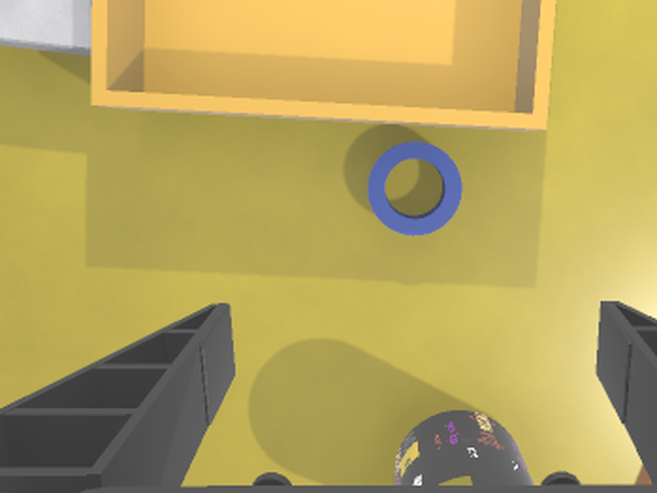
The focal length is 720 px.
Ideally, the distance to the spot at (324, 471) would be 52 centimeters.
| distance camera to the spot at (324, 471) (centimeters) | 42.3 |
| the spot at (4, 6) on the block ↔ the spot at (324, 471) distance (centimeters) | 29.6 |
